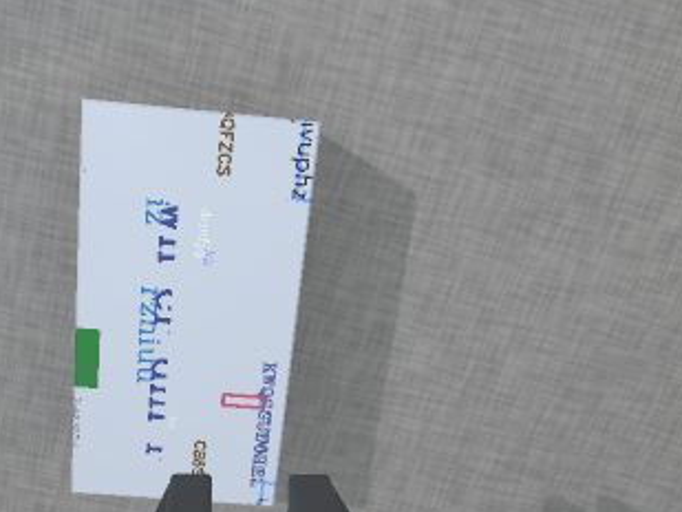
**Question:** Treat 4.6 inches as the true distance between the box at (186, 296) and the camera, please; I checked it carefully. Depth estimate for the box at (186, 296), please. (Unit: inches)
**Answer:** 4.6 inches

